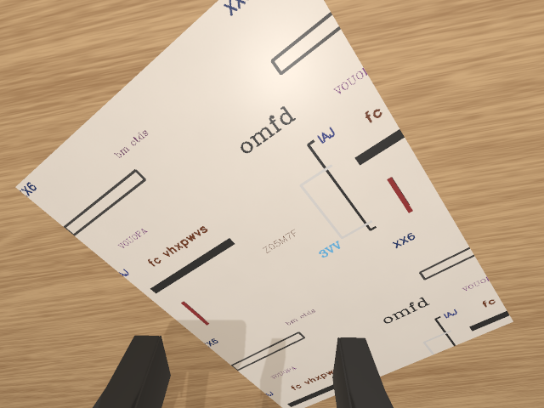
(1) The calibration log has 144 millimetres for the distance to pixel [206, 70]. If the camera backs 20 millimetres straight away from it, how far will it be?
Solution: 164 millimetres
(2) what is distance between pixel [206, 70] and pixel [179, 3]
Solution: 25 millimetres
